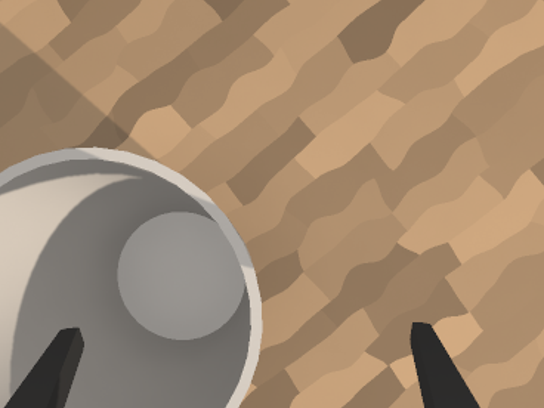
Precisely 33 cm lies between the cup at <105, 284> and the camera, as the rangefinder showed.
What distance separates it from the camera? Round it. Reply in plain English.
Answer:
The distance from the camera to the cup at <105, 284> is 33 cm.
